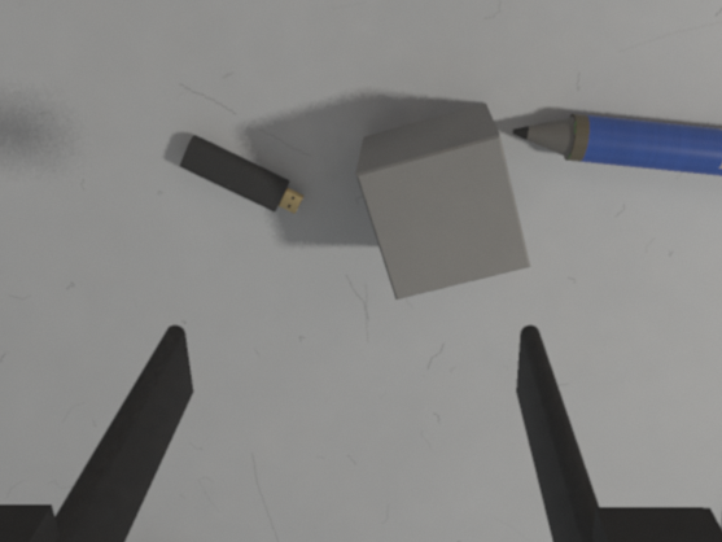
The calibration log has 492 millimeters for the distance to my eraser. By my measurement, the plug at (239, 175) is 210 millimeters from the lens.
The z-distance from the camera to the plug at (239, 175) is 210 millimeters.
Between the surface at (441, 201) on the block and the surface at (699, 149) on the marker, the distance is 74 millimeters.
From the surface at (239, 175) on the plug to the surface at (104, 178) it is 42 millimeters.
